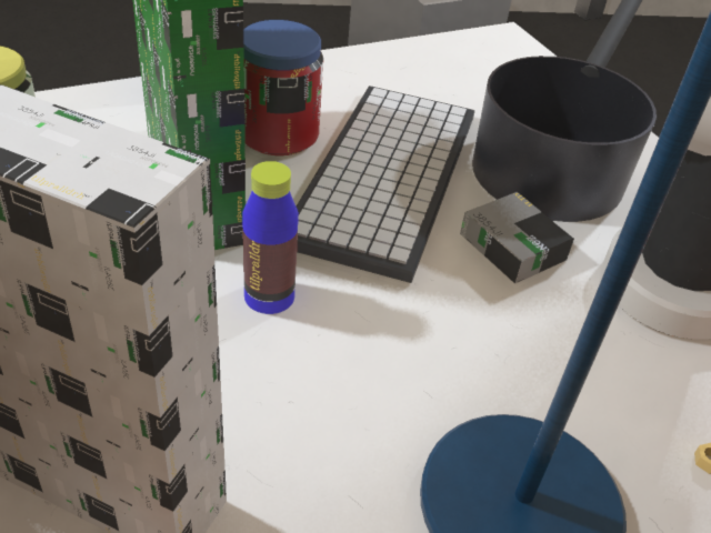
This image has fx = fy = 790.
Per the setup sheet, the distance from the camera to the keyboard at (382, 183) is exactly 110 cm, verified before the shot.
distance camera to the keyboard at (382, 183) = 110 cm.
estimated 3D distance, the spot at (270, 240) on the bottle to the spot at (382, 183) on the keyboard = 29.1 cm.
